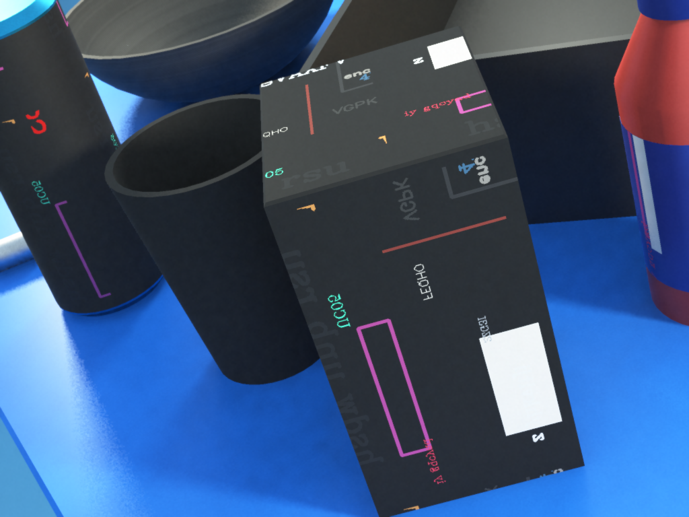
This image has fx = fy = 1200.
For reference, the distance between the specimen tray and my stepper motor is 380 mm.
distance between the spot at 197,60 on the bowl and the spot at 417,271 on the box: 324 mm
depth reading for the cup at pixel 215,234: 398 mm
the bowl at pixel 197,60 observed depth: 613 mm
